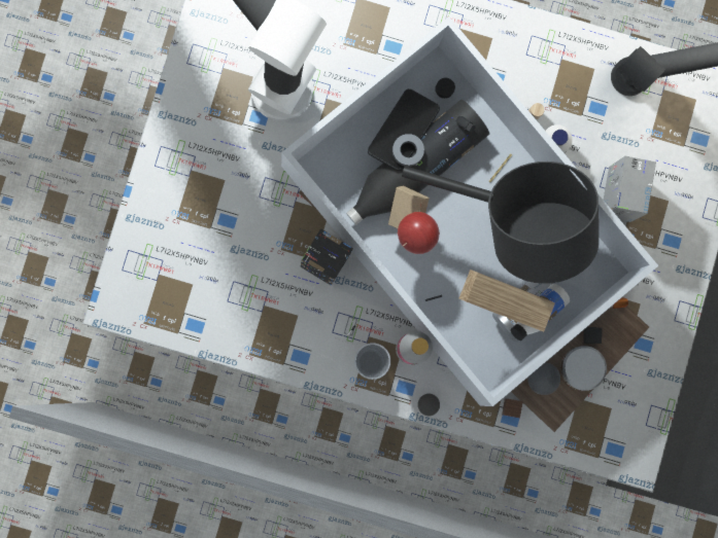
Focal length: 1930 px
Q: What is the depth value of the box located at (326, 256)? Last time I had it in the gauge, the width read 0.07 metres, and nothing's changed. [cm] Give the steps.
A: True size = 7.0 cm (as stated)
Edges: (309, 247), (342, 267)
Size in the image = √((342 - 309)² + (267 - 247)²) = 39 px
Depth = focal length · true size / size in the image = 1930 · 7.0 / 39 = 346.4 cm
